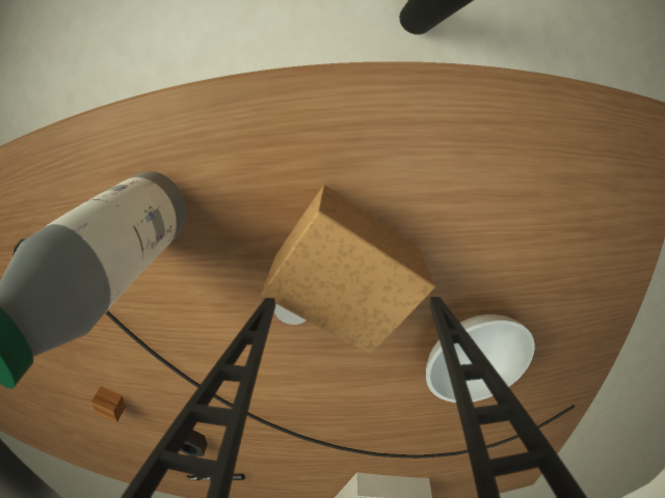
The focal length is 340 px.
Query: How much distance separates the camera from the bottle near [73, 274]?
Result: About 4 inches
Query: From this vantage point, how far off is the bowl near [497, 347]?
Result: About 9.3 inches
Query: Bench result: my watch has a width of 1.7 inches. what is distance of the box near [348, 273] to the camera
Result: About 6.4 inches
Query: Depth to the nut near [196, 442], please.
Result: About 11.8 inches
